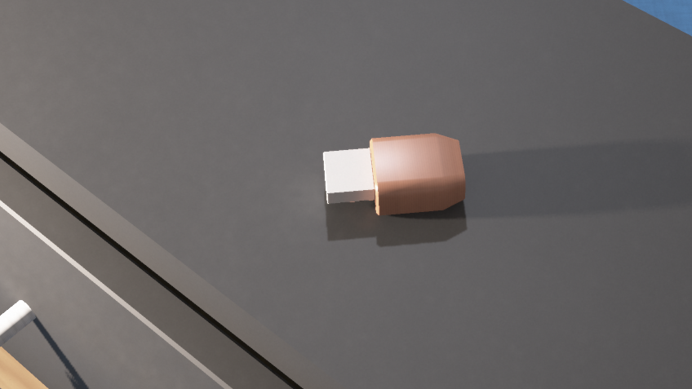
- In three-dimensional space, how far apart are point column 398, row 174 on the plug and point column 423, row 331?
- 4.3 cm
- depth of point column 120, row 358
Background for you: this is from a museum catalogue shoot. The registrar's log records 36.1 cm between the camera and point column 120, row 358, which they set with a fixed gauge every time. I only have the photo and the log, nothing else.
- 36.1 cm
